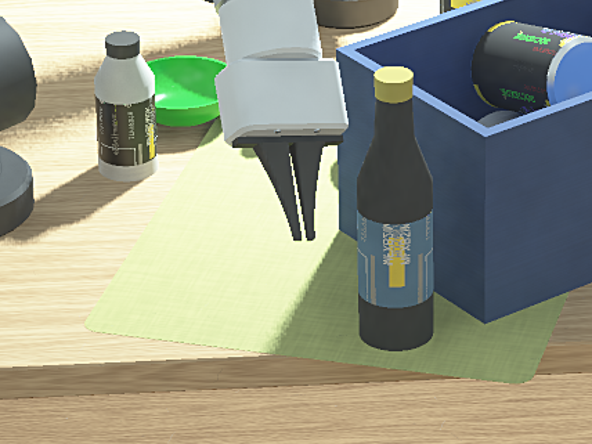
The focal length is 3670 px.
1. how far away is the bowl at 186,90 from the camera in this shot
about 3.3 m
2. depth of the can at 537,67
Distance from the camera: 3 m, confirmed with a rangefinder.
3 m
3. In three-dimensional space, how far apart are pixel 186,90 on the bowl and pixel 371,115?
about 0.4 m
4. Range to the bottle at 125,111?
about 3.1 m
